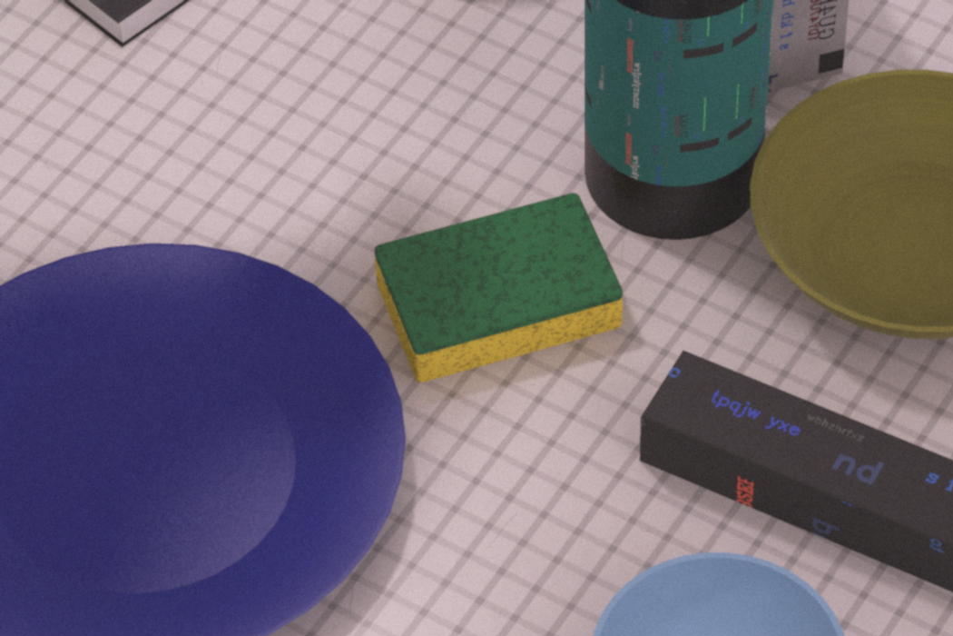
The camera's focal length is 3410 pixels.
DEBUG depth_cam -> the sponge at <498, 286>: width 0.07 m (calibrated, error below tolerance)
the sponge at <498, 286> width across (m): 0.07
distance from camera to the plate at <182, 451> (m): 1.54
